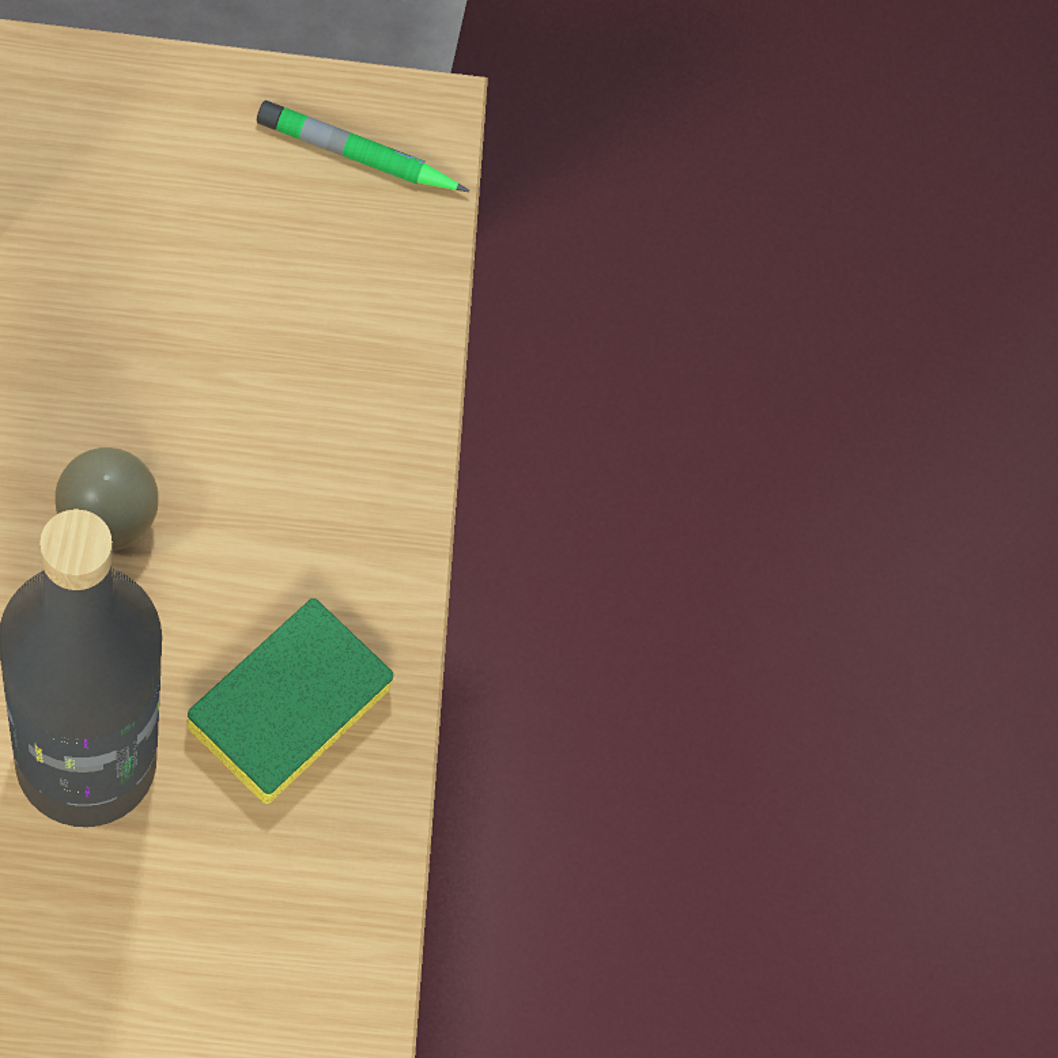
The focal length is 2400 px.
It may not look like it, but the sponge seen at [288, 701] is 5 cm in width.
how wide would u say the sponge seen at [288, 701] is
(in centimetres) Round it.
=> 5 cm.
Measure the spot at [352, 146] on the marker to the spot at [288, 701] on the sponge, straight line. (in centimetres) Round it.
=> Roughly 27 cm.
